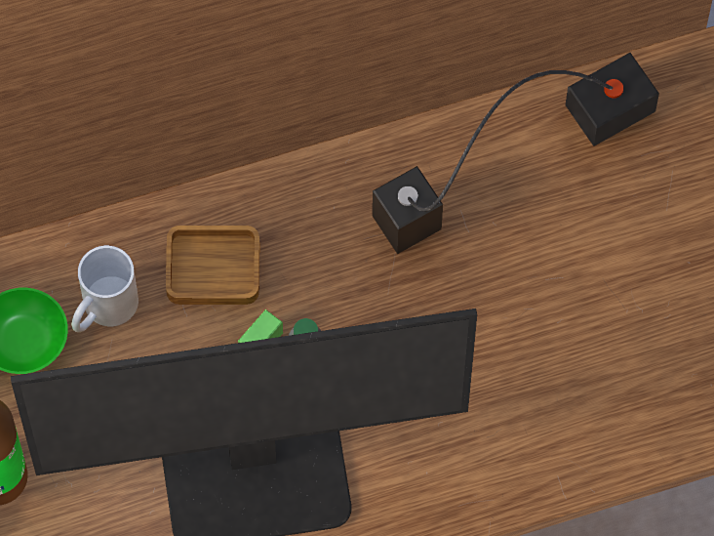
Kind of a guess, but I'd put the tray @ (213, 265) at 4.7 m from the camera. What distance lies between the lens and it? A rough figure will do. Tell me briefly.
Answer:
The tray @ (213, 265) sits about 4.3 m away.
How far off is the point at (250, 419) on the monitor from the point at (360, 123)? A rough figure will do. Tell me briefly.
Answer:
1.1 m
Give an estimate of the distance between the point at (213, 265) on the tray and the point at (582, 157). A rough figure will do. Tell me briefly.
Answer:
I'd say 0.5 m.
